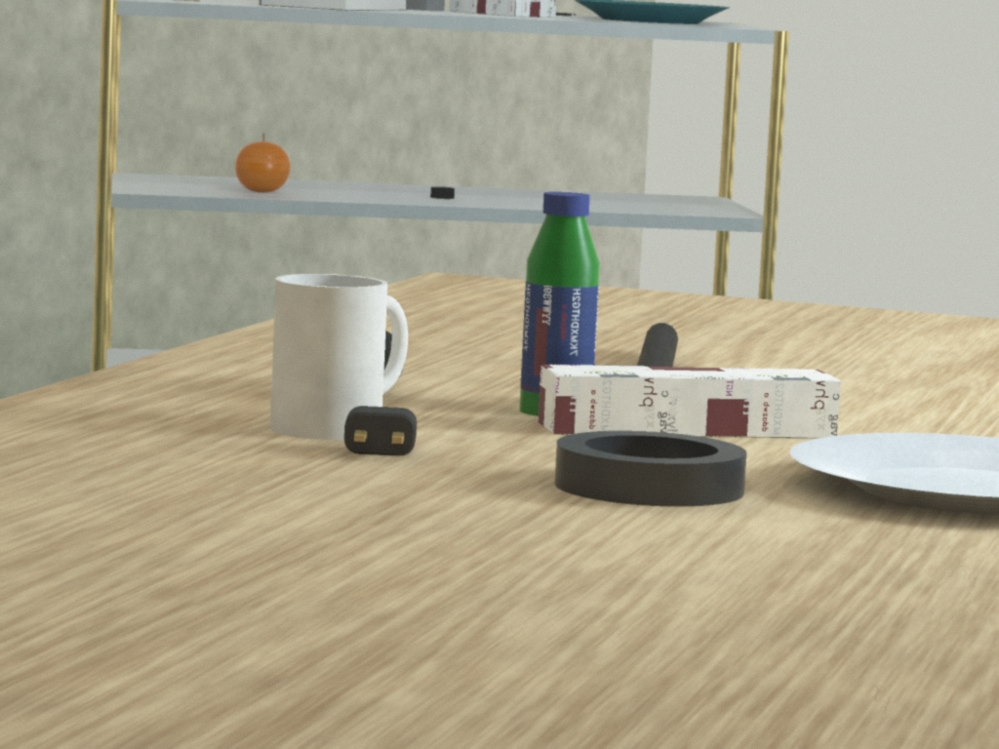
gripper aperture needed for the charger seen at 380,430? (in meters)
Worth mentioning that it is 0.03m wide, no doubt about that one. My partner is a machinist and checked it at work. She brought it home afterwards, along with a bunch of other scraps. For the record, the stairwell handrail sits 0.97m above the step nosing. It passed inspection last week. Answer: 0.03m
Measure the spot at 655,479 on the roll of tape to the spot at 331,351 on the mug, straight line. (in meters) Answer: 0.27m
